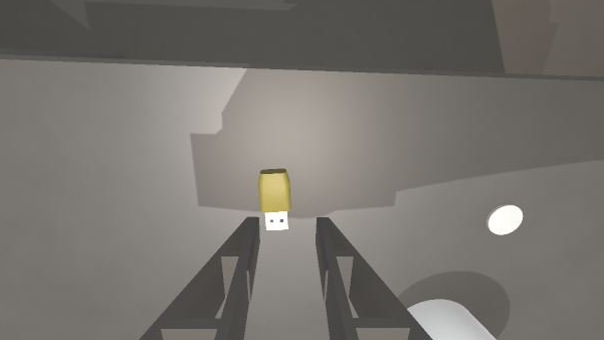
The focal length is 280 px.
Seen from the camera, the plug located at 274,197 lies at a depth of 0.141 meters.
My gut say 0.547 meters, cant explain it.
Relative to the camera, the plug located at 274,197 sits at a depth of 0.141 meters.
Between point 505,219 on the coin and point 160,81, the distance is 0.197 meters.
